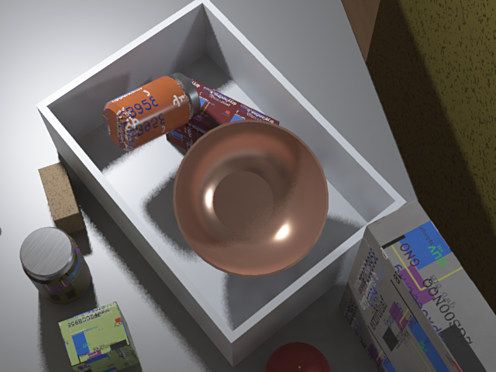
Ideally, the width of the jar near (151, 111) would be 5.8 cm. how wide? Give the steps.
Distance from the camera ≈ 100.0 cm
Endpoints: (140, 87), (163, 134)
Size in the image = √((163 − 140)² + (134 − 87)²) = 52 px
Focal length ≈ 830 px
Actual size = distance from the camera × size in the image ÷ focal length = 100.0 × 52 ÷ 830 = 6.3 cm
